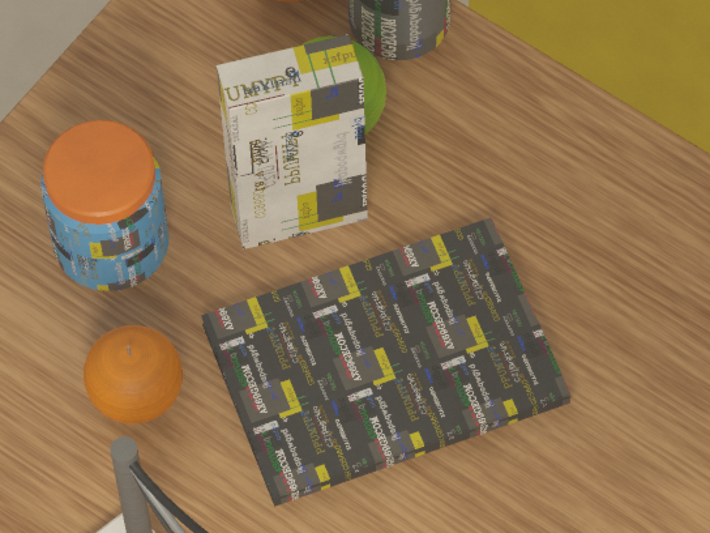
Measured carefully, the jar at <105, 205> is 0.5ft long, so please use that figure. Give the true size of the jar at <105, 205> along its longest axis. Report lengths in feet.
0.5ft.
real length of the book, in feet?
0.9ft end to end.
